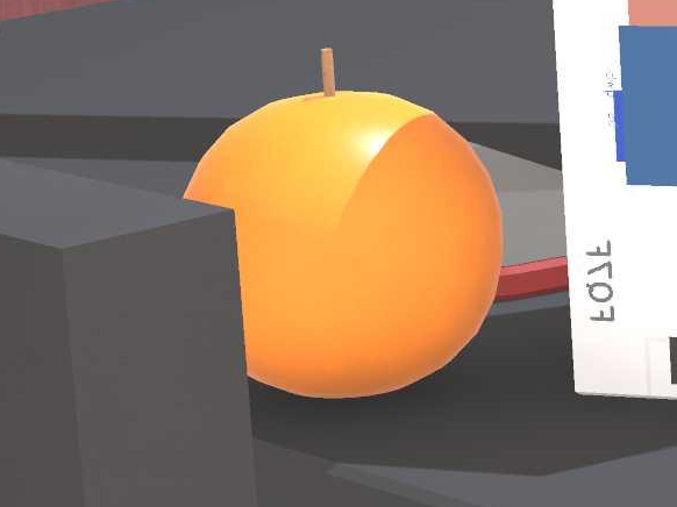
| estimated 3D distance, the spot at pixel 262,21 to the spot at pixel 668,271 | 548 mm |
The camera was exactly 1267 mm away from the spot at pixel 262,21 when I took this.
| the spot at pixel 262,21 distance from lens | 1267 mm |
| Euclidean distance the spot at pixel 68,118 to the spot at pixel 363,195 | 392 mm |
